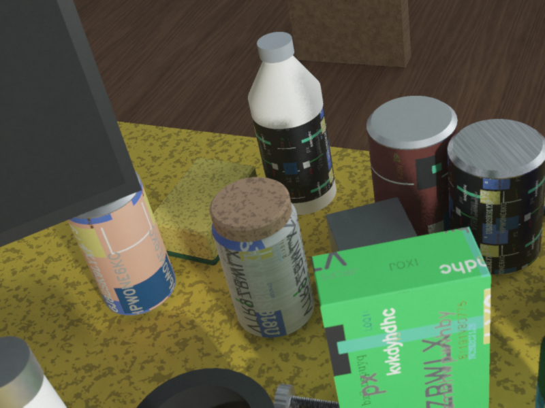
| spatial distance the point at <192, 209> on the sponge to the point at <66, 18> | 27.1 centimetres |
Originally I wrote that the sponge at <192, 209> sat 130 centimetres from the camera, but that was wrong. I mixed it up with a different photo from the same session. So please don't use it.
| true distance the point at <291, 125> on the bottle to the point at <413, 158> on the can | 11.4 centimetres |
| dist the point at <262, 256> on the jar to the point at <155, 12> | 243.7 centimetres |
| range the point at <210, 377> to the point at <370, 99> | 168.7 centimetres |
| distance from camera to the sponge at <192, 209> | 69.6 centimetres |
